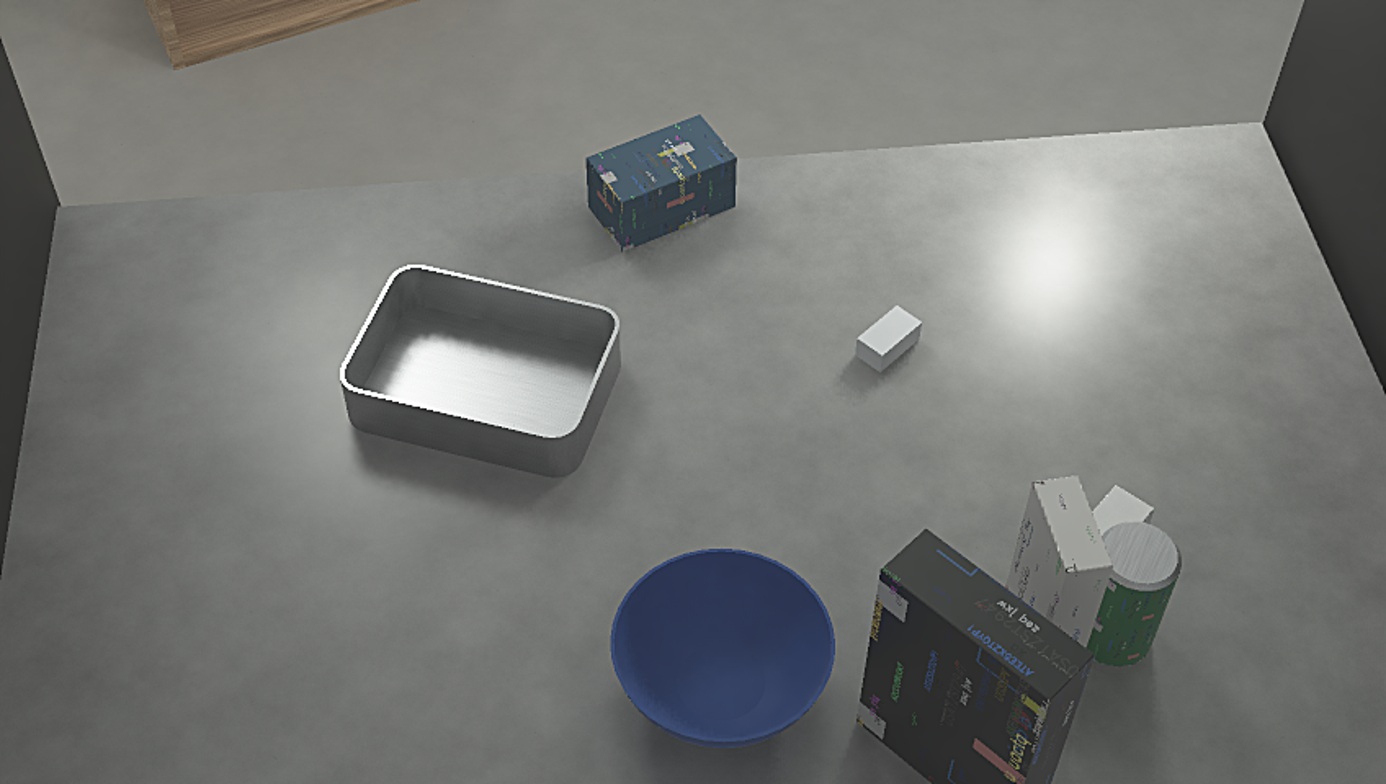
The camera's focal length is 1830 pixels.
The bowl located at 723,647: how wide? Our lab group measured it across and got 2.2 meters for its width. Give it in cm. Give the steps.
2.2 meters can't be right, so I'll go by the picture.
Depth ≈ 147.7 cm
Edge pixels: (648, 572), (796, 720)
Apparent size = √((796 - 648)² + (720 - 572)²) = 209 px
Physical size = depth · apparent size / focal length = 147.7 · 209 / 1830 = 16.9 cm
